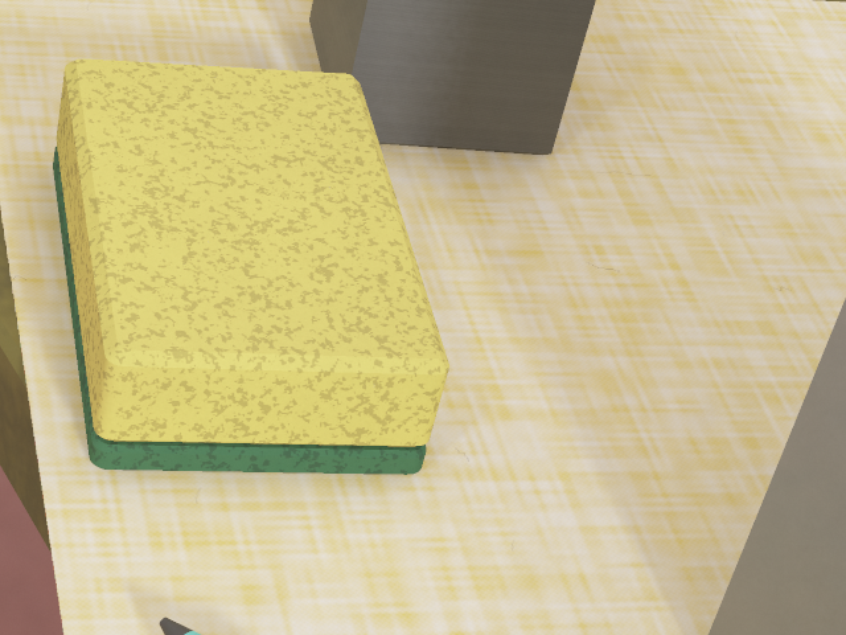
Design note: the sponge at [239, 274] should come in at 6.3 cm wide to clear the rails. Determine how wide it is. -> 7 cm
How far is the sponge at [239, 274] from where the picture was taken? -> 40.3 cm
